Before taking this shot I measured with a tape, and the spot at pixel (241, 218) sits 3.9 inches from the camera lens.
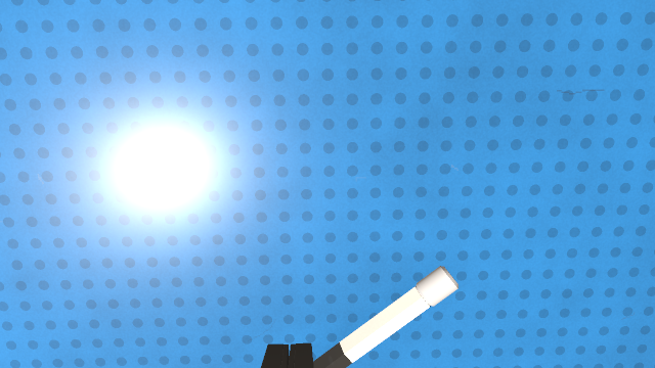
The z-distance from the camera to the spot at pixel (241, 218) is 3.9 inches.
